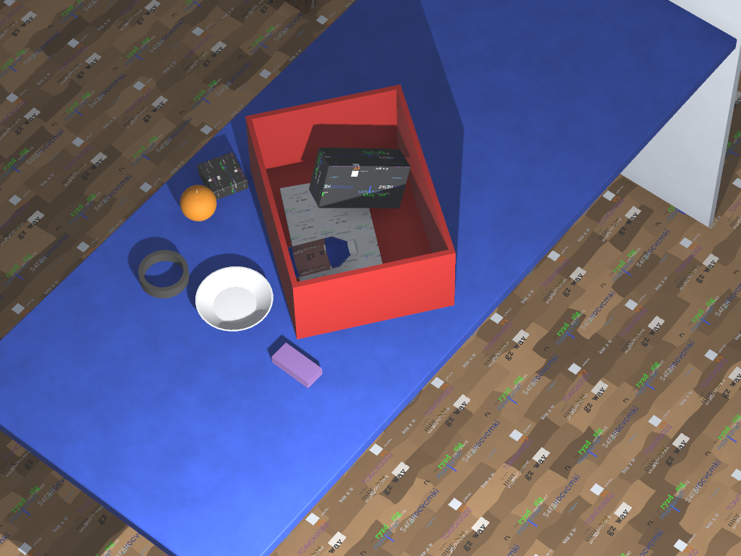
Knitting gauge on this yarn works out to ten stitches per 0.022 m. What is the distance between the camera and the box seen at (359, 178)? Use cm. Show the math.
Actual size: about 11.2 cm
Opposite edges: (359, 208), (360, 149)
Size in pixels = sqrt((360 - 359)^2 + (208 - 149)^2) = 59 px
Focal length: about 2340 px
Depth = focal length * actual size / size in pixels = 2340 * 11.2 / 59 = 444.2 cm
